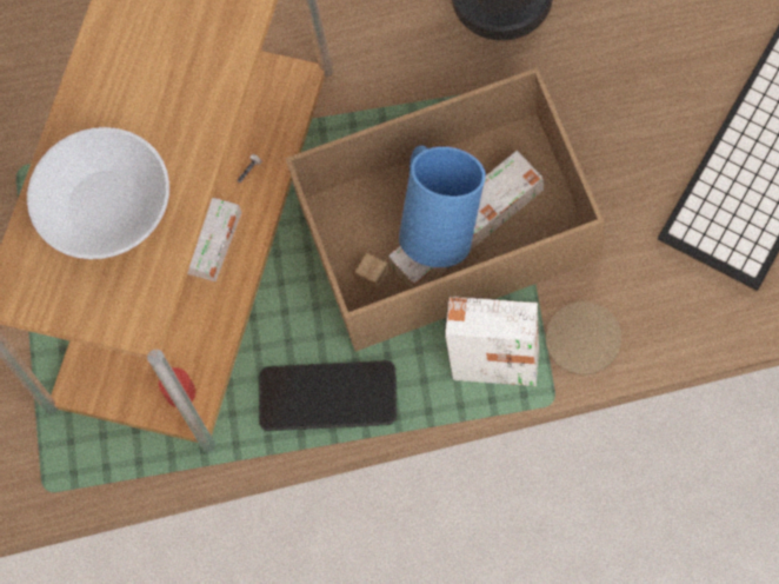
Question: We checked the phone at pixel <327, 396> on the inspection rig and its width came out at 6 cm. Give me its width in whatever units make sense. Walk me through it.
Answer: Real size = 6.0 cm (given)
So the width is 6.0 cm.
